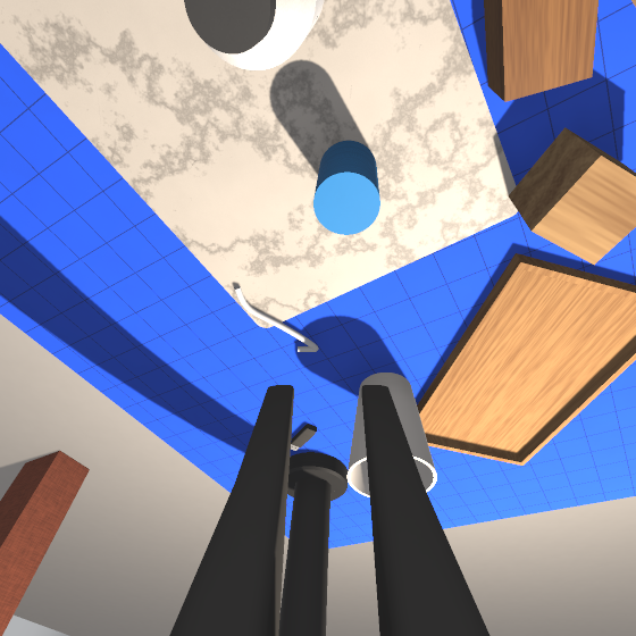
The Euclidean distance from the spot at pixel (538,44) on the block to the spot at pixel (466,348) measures 24.5 cm.
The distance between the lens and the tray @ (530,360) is 41.7 cm.
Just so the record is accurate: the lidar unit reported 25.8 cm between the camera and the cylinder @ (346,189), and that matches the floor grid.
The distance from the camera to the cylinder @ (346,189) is 25.8 cm.
